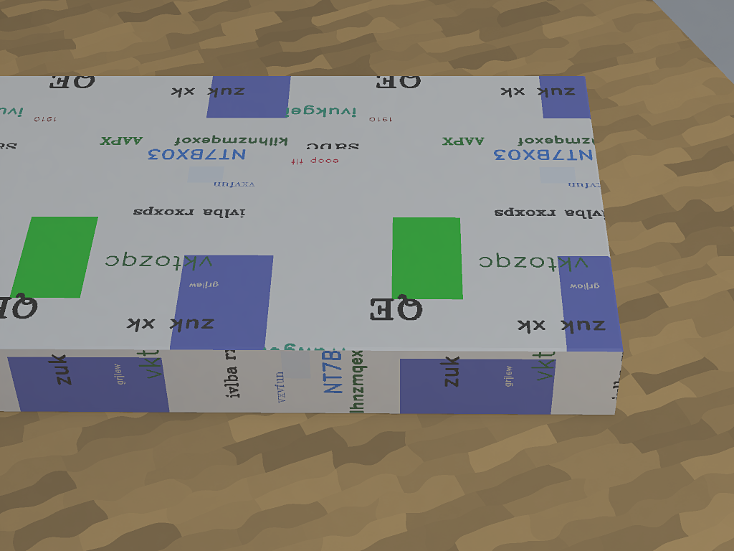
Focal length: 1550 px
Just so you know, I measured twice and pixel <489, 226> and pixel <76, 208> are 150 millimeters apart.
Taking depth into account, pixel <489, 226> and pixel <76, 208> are 150 millimeters apart.
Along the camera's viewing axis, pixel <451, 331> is 514 millimeters out.
